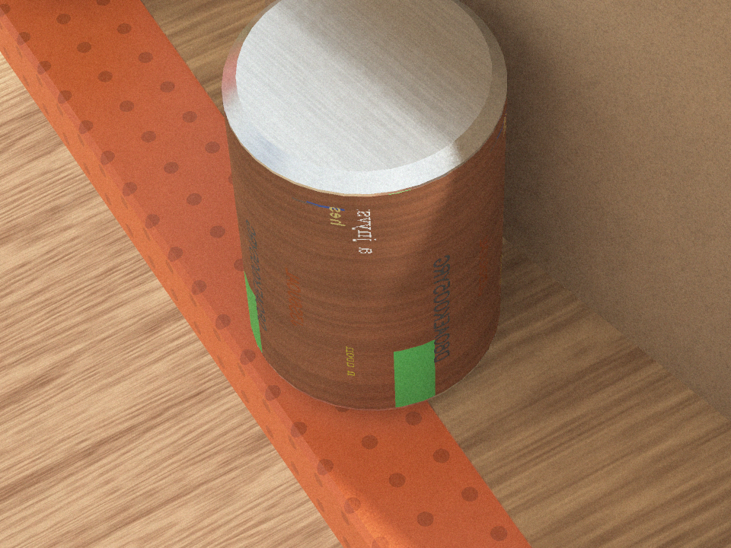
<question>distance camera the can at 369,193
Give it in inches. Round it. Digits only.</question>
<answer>22</answer>
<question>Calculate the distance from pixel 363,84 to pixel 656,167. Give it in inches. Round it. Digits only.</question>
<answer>3</answer>
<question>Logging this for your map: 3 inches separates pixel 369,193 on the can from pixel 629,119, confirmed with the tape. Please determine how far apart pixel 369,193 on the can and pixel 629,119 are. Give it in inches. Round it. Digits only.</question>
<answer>3</answer>
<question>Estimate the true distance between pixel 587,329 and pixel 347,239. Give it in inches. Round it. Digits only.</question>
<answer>5</answer>
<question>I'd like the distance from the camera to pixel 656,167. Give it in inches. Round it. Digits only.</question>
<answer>24</answer>
